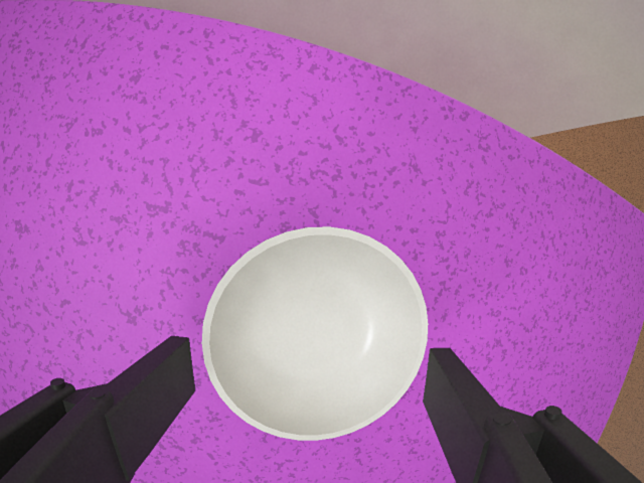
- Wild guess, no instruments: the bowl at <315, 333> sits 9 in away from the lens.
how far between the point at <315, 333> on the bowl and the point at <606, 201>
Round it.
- It's about 9 in.
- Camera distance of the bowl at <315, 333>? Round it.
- Depth: 6 in.
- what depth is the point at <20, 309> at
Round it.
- Close to 5 in.
